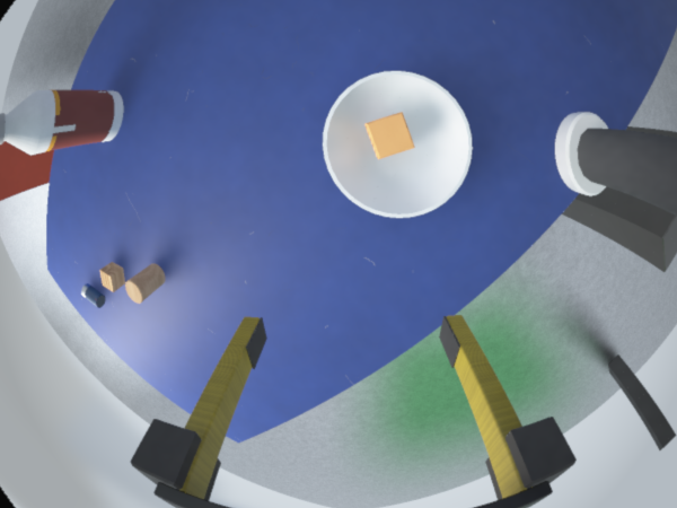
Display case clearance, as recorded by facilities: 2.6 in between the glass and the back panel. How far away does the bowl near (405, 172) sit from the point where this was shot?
About 8 in.

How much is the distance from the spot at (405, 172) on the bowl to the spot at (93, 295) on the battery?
About 20 in.

